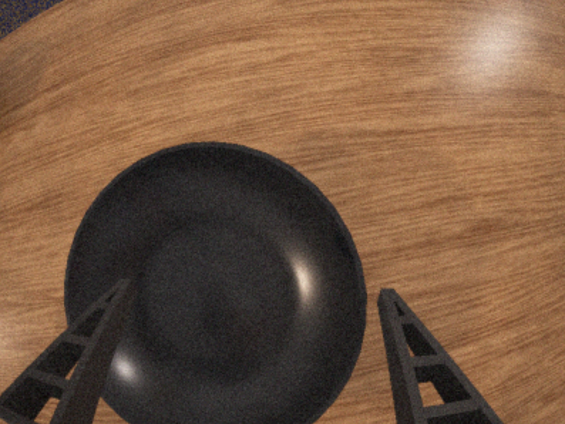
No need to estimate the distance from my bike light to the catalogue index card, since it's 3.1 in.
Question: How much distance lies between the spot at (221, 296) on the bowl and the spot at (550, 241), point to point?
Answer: 9.2 in

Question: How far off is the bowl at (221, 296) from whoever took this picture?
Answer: 6.8 in

